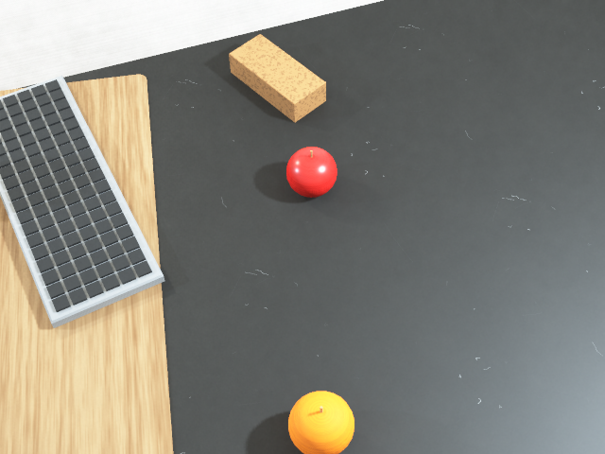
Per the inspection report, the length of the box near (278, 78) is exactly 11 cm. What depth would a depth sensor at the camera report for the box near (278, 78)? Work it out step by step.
True size = 11.0 cm (from the question)
Edges: (240, 47), (316, 107)
Size in pixels = sqrt((316 - 240)^2 + (107 - 47)^2) = 97 px
Focal length: about 890 px
Distance = focal length * true size / size in pixels = 890 * 11.0 / 97 = 100.9 cm
